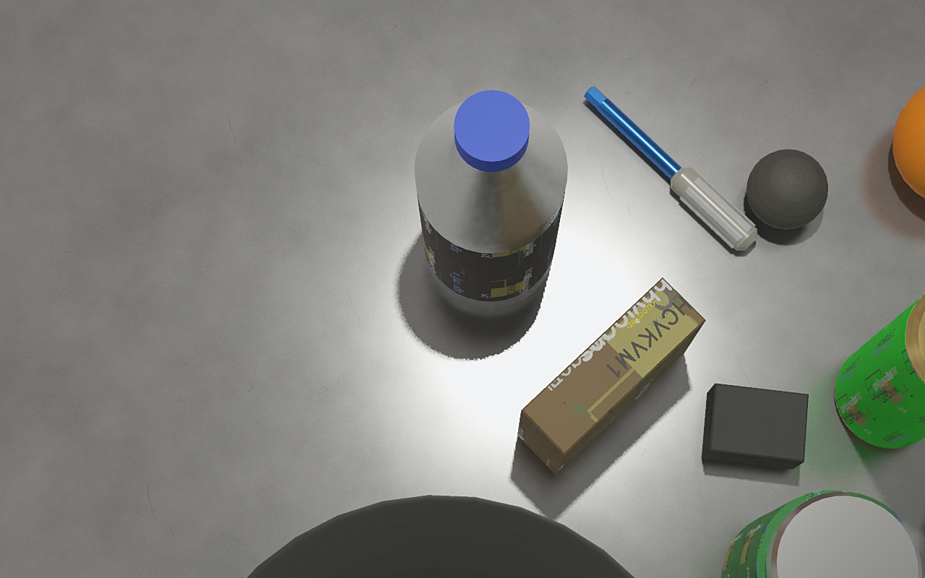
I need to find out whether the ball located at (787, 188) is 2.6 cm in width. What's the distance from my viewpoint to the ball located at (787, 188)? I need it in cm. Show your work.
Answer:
True span ≈ 3.9 cm
Opposite edges: (749, 201), (826, 176)
Span in the image = √((826 − 749)² + (201 − 176)²) = 81 px
Focal length ≈ 1480 px
Depth = focal length × true span / span in the image = 1480 × 3.9 / 81 = 71.3 cm
